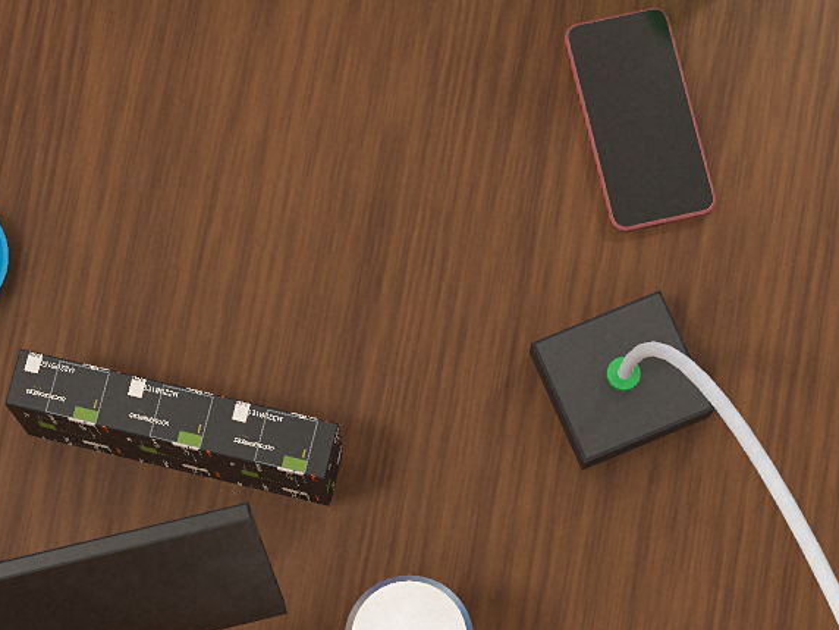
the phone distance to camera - 4.8 feet
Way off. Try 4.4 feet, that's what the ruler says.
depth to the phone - 4.4 feet
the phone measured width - 0.2 feet
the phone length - 0.4 feet
